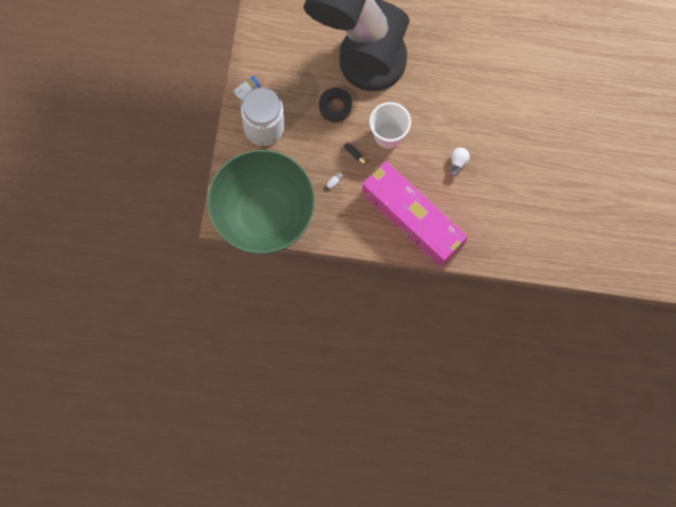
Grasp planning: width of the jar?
Something like 0.07m.
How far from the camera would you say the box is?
Roughly 2.74m from the viewpoint.
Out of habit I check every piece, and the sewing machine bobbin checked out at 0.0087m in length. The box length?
Maybe 0.21m.
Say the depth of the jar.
Maybe 2.72m.
